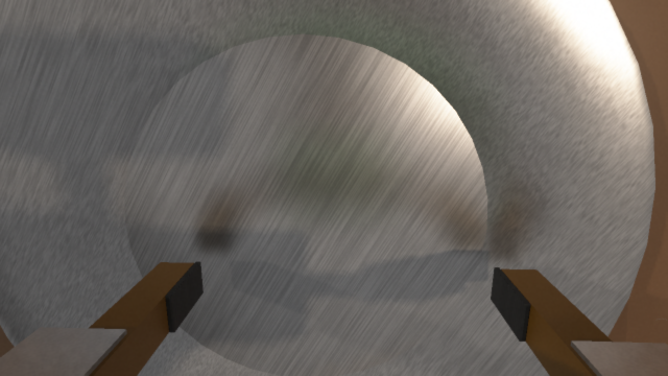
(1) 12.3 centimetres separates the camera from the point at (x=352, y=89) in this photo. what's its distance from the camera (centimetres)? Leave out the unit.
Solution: 12.3
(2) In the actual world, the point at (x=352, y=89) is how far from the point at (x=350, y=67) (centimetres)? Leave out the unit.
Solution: 0.7
